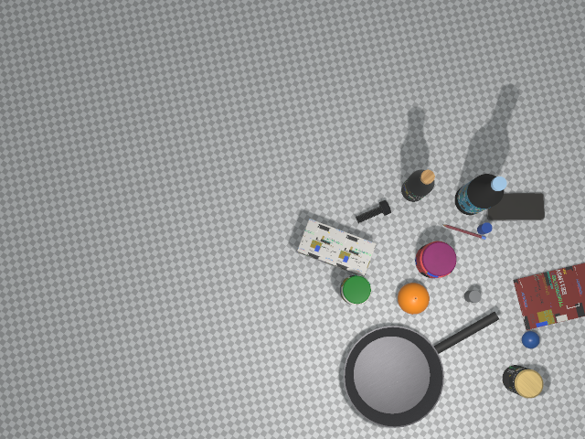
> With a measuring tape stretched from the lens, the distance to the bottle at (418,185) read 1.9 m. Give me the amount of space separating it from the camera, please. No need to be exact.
The camera is 1.9 m from the bottle at (418,185).
